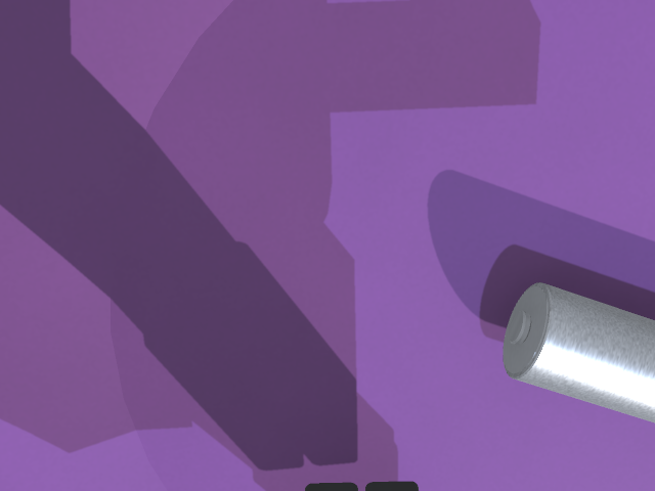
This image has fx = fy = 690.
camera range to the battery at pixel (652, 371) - 3.6 inches
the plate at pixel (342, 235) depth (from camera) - 4 inches
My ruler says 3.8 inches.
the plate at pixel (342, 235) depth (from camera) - 3.8 inches
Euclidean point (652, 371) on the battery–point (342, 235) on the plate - 1.8 inches
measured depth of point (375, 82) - 3.6 inches
